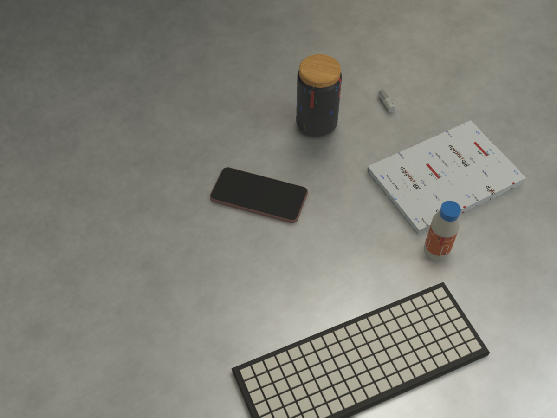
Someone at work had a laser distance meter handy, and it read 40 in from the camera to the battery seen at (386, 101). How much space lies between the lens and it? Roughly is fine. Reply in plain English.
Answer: 40 in from the camera.
